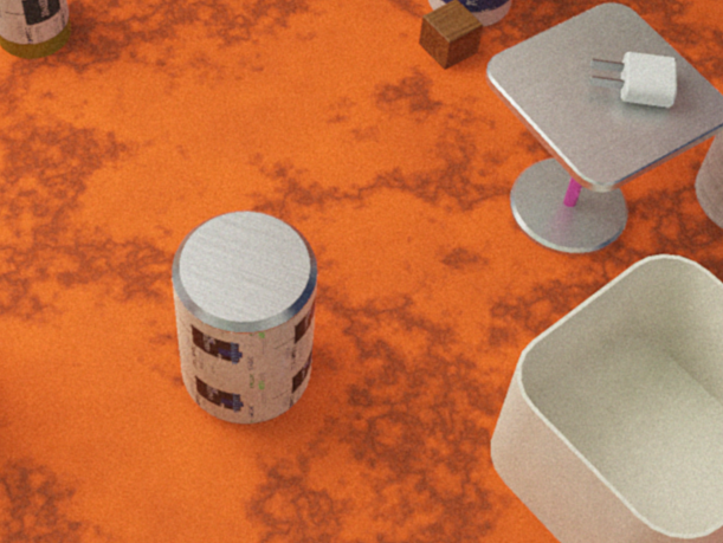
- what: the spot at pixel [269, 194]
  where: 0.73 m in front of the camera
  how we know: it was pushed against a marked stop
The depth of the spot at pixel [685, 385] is 0.678 m.
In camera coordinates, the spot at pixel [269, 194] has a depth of 0.73 m.
